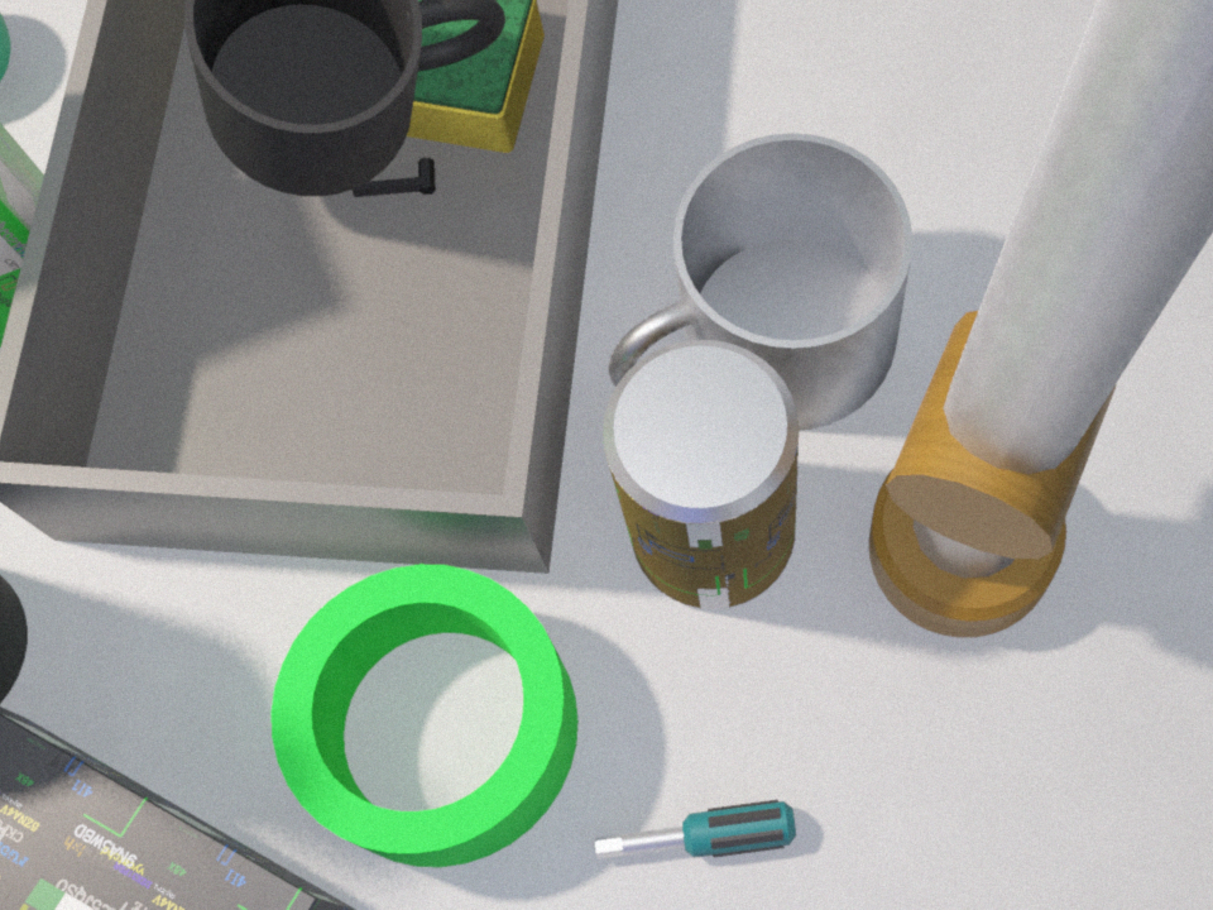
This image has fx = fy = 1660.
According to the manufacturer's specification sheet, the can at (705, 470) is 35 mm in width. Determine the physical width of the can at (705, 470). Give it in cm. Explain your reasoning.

Physical size ≈ 3.5 cm (your figure)
Answer: 3.5 cm
